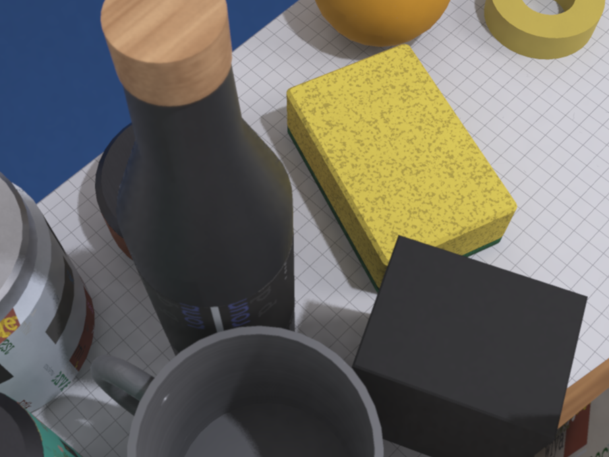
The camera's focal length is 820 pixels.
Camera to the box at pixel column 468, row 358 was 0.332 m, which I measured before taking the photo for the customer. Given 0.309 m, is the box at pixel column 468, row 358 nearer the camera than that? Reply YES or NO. NO
